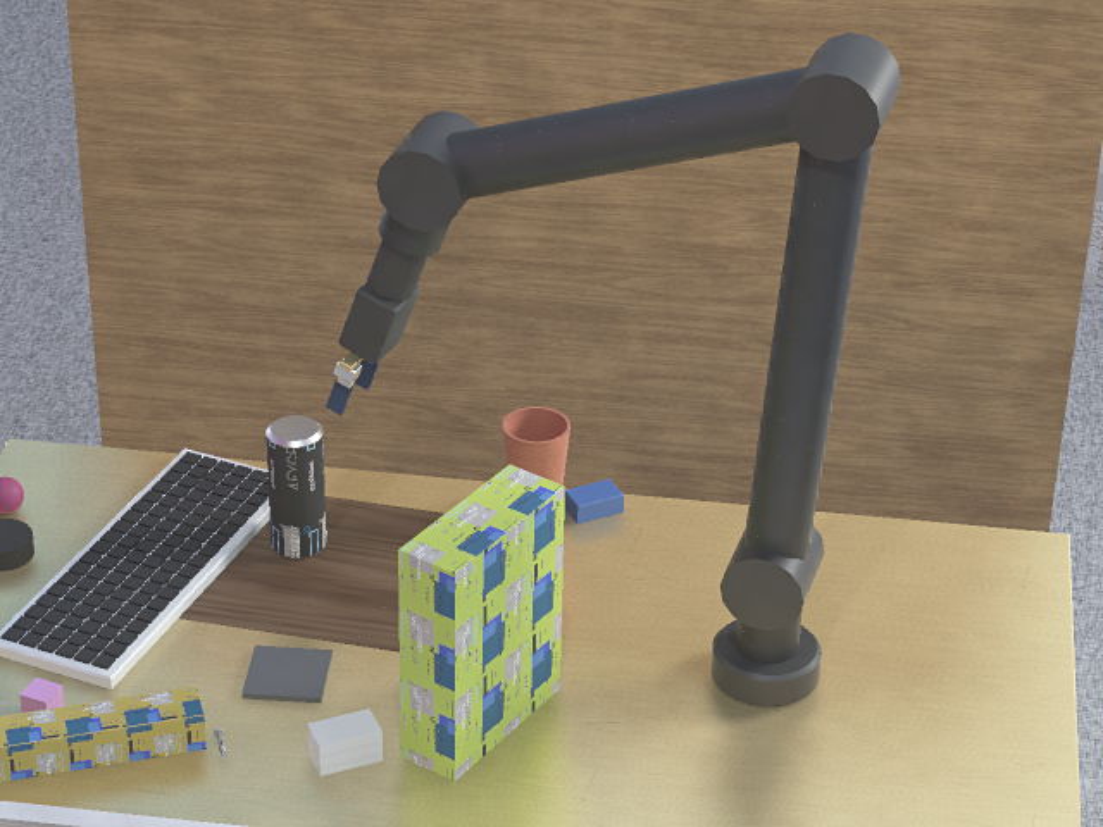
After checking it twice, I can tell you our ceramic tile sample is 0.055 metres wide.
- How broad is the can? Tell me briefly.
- The can measures 0.05 metres across.
